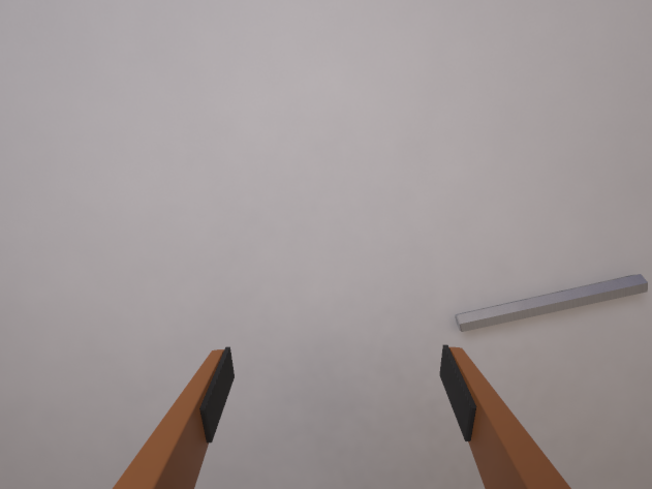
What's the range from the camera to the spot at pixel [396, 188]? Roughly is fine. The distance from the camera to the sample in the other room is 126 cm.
roughly 14 cm
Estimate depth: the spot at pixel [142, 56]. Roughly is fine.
roughly 13 cm
